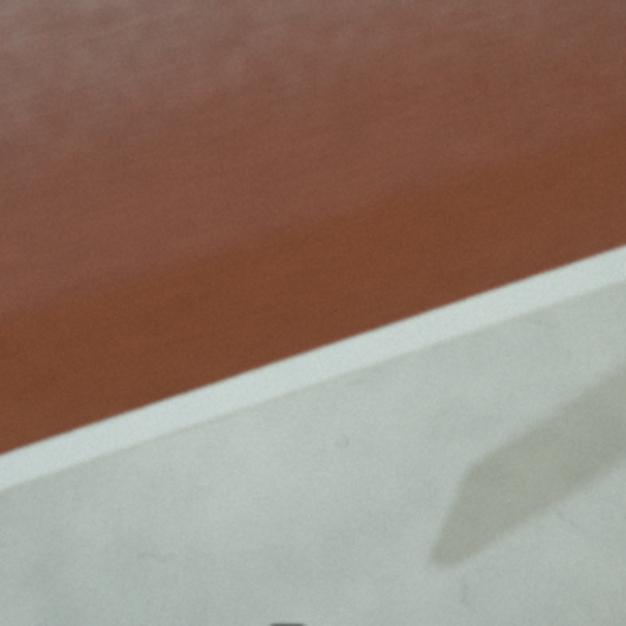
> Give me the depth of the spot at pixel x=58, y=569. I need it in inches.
7 inches.
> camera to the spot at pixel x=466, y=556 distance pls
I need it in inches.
6.6 inches.
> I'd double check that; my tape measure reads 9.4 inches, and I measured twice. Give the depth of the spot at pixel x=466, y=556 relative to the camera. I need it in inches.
9.4 inches.
